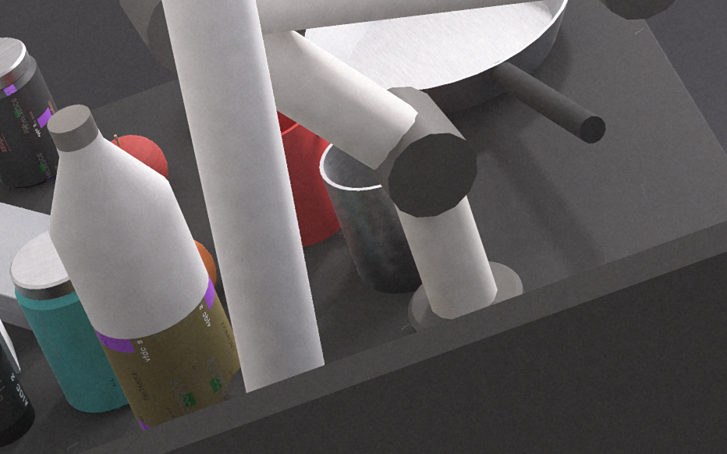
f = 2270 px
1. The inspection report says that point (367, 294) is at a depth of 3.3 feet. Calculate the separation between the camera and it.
3.3 feet
